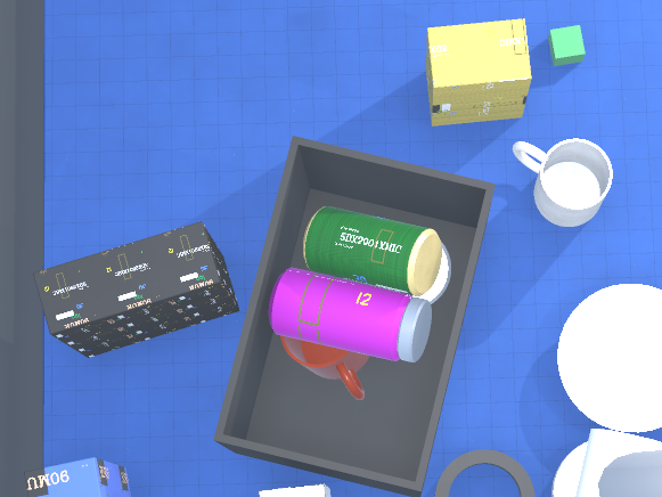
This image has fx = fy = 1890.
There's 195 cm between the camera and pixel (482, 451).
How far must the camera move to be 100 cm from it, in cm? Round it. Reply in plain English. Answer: It works out to 95 cm.
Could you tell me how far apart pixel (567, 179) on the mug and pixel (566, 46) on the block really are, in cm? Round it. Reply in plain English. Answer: It comes to 14 cm.
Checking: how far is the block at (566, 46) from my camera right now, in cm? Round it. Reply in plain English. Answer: 201 cm.
